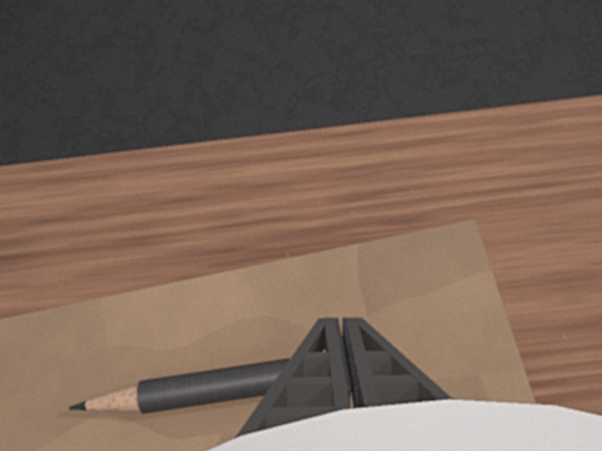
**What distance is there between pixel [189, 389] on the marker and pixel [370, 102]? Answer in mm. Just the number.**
1003

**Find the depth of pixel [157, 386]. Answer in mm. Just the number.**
245

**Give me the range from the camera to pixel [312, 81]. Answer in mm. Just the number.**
1199

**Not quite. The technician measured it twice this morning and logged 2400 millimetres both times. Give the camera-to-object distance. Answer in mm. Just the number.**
2400

